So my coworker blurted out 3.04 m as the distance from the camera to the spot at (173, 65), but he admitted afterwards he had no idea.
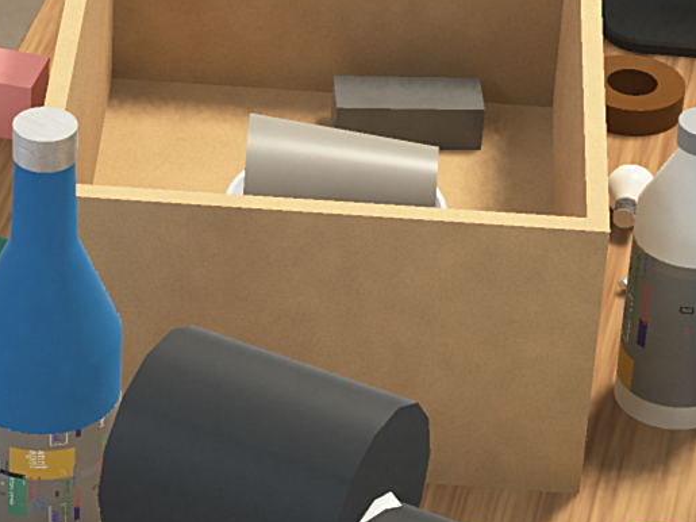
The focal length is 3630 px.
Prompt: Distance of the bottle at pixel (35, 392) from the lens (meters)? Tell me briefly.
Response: 1.71 m, roughly.

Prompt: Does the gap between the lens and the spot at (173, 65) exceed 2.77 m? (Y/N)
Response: N.

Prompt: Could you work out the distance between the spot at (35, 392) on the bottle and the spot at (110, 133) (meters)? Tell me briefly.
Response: It comes to 0.53 m.

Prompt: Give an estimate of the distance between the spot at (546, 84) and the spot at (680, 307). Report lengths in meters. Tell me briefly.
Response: It's about 0.34 m.

